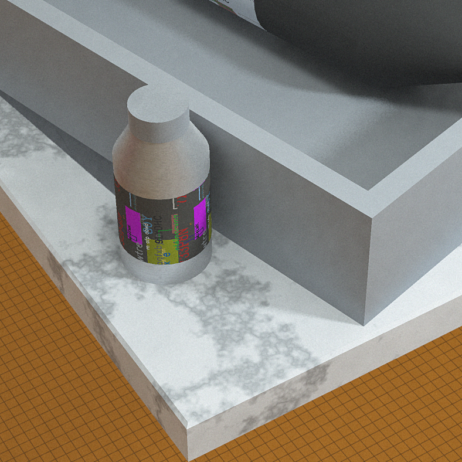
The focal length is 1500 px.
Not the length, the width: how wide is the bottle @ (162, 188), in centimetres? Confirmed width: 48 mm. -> The answer is 4.8 centimeters.
